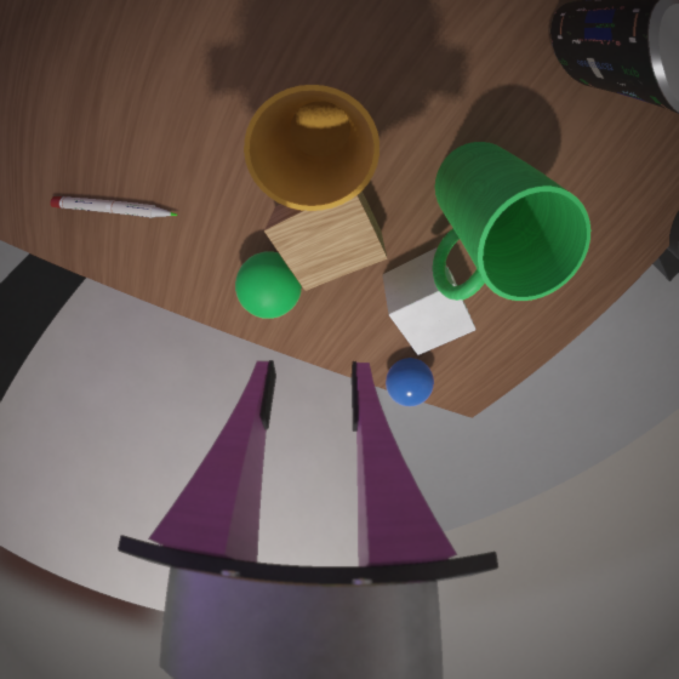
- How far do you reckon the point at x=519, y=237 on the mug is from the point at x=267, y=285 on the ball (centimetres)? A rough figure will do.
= 20
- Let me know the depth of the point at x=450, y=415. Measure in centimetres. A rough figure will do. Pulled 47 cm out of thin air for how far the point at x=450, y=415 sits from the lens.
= 204
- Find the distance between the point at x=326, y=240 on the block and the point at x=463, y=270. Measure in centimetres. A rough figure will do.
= 14
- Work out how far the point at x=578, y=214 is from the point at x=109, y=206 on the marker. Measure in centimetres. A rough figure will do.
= 35
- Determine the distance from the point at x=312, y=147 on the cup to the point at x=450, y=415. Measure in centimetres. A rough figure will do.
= 207
